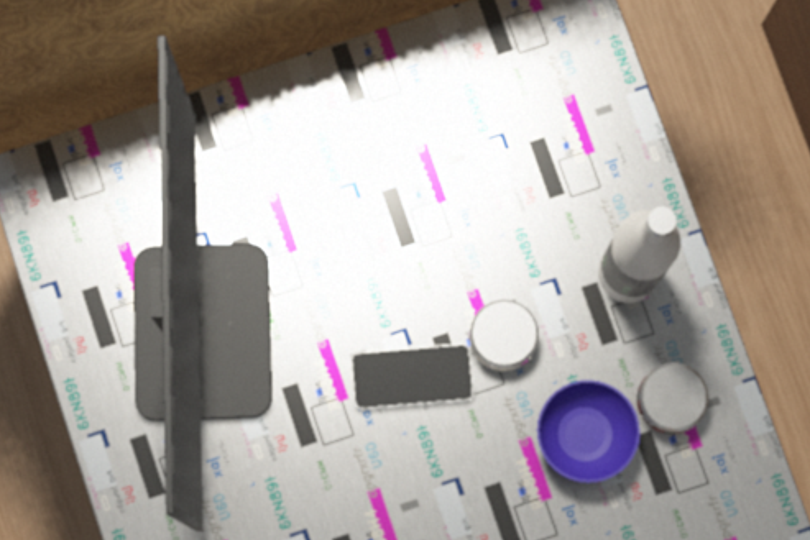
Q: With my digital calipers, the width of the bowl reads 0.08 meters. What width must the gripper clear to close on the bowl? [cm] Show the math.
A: True span ≈ 8.0 cm (your figure)
Answer: 8.0 cm
